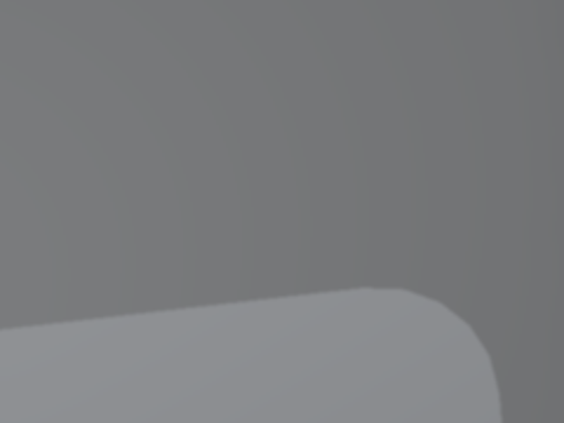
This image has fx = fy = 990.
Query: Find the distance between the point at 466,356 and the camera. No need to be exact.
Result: 0.19 m
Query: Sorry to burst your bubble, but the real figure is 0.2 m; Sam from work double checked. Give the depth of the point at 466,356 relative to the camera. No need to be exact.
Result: 0.2 m
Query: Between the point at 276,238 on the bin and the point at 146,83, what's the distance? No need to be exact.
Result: 0.04 m
